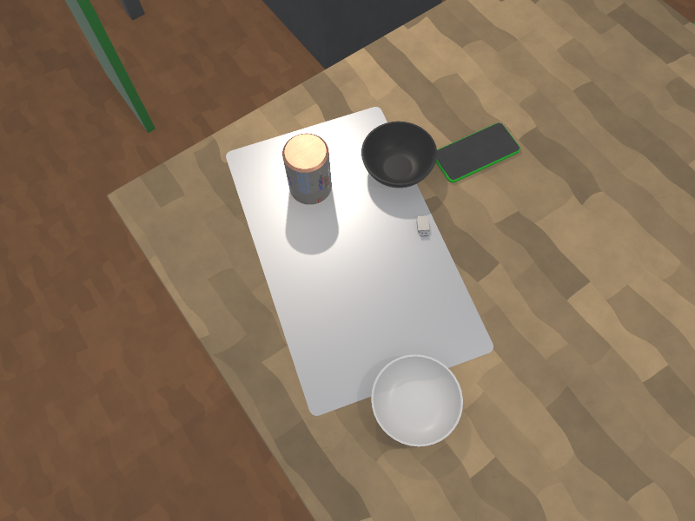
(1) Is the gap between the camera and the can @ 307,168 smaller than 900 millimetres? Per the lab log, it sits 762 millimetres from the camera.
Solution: yes
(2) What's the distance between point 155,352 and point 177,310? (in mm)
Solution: 121 millimetres
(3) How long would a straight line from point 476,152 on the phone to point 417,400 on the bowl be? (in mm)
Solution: 367 millimetres
